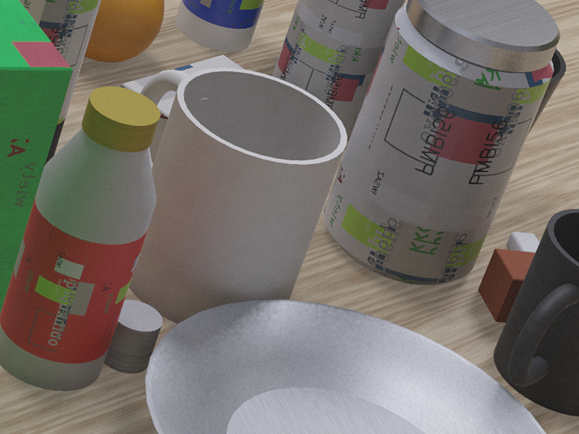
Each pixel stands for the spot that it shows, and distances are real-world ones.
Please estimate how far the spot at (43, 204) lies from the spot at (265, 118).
Just about 16.9 centimetres.
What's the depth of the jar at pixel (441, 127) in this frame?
It's 116.5 centimetres away.
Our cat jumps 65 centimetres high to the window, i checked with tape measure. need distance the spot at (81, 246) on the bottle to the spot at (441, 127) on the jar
Approximately 22.6 centimetres.
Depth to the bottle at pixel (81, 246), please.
Depth: 101.3 centimetres.
